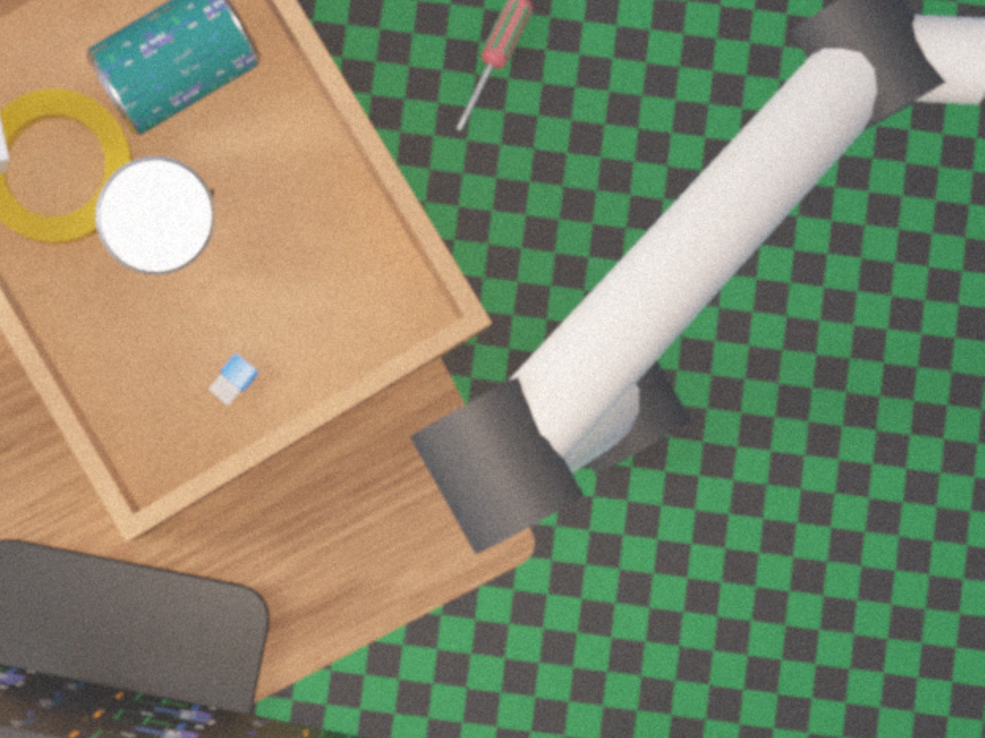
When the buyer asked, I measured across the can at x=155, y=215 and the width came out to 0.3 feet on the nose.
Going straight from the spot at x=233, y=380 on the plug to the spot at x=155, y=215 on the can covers 0.5 feet.
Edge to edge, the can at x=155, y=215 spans 0.3 feet.
